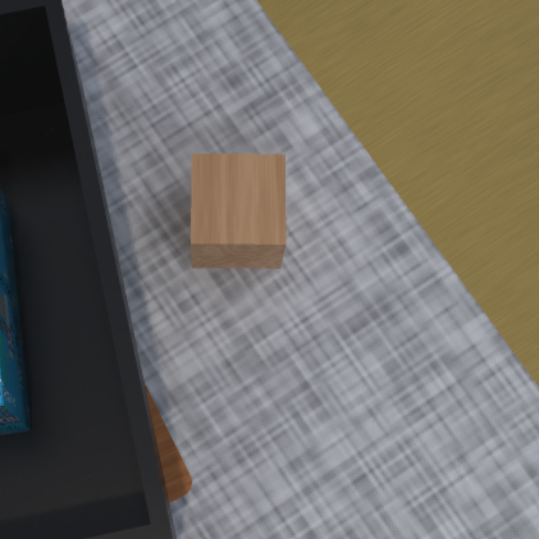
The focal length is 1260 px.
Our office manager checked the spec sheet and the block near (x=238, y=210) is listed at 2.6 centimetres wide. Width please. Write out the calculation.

Real span ≈ 2.6 cm, as given
No estimate is needed, so the answer is 2.6 cm.
